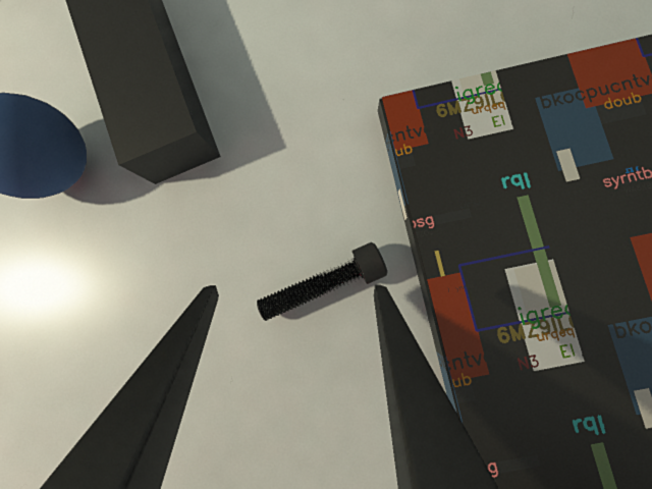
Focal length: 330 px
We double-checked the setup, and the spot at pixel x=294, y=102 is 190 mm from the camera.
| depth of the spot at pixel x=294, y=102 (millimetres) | 190 |
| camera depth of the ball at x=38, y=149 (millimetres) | 154 |
